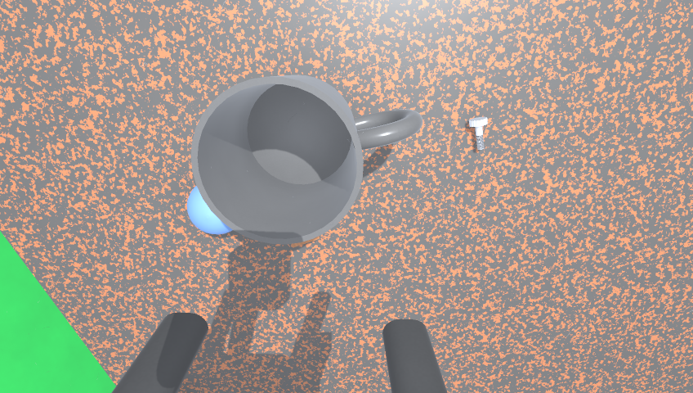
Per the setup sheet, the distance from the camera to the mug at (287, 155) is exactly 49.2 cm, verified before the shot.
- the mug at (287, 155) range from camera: 49.2 cm
